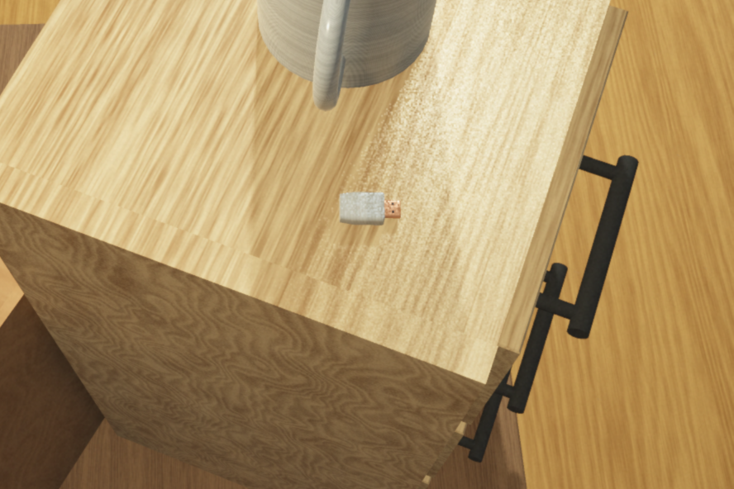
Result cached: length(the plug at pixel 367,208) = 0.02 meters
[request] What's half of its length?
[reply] 0.01 meters
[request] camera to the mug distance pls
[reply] approx. 0.302 meters
